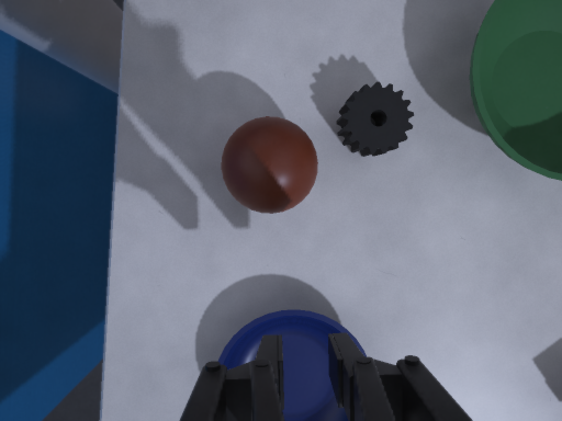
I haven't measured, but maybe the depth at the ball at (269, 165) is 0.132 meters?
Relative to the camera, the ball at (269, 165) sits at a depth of 0.169 meters.
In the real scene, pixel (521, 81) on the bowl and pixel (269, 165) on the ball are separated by 0.145 meters, point to point.
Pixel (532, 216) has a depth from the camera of 0.219 meters.
